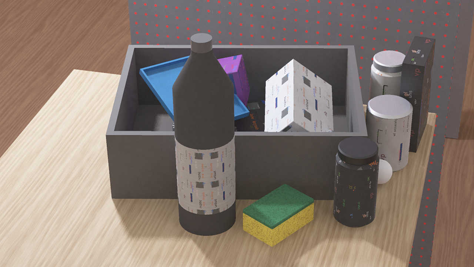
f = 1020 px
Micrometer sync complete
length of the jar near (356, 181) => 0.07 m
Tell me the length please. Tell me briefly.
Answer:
0.07 m, going by the figure you gave.
